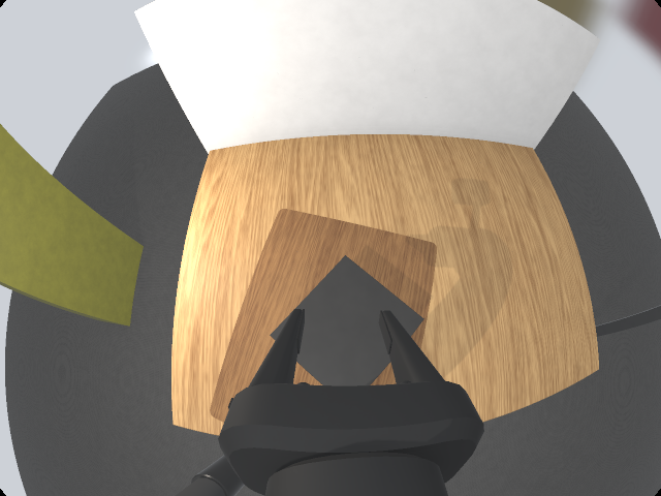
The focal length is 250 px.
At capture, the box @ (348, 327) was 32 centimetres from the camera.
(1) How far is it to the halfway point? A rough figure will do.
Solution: 16 centimetres.
